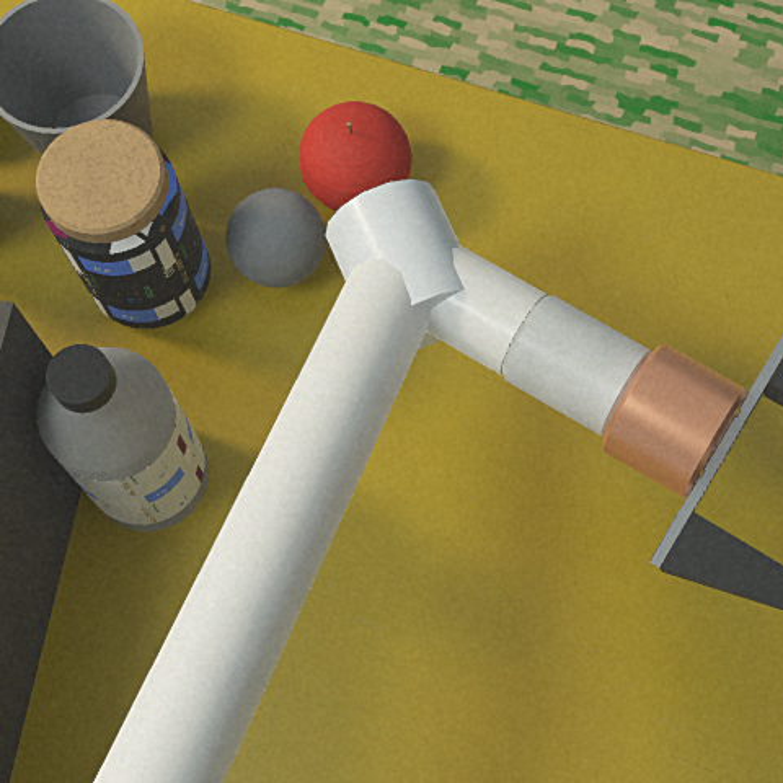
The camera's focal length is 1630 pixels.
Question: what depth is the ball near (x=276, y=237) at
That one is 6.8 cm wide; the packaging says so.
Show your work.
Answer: Physical size = 6.8 cm (your figure)
Edge pixels: (241, 202), (311, 273)
Size in pixels = √((311 - 241)² + (273 - 202)²) = 100 px
Distance = focal length × physical size / size in pixels = 1630 × 6.8 / 100 = 110.8 cm
